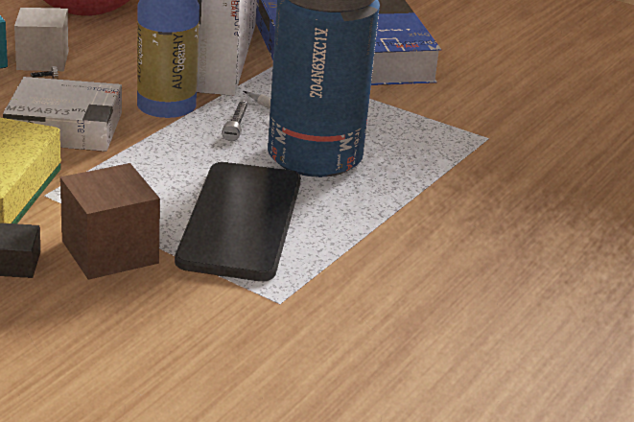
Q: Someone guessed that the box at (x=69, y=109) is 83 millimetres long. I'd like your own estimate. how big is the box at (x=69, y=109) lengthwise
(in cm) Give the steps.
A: Distance from the camera ~ 102.4 cm
Edge pixels: (5, 109), (119, 118)
Size in pixels = sqrt((119 - 5)**2 + (118 - 109)**2) = 114 px
Focal length ~ 1260 px
Physical size = distance from the camera * size in pixels / focal length = 102.4 * 114 / 1260 = 9.3 cm
